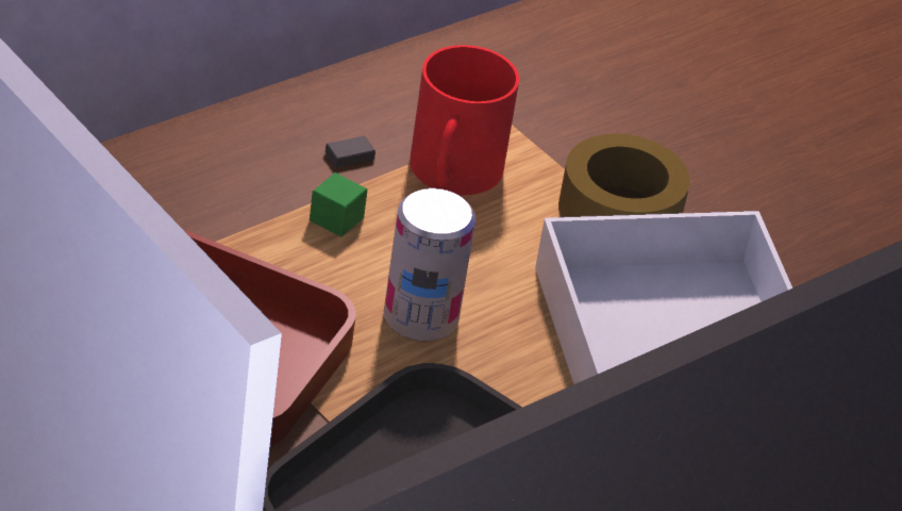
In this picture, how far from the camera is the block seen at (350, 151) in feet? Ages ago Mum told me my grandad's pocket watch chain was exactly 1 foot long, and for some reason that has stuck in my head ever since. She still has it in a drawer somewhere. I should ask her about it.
8
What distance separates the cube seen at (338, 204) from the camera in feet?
8
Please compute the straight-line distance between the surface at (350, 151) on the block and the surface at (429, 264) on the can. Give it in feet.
1
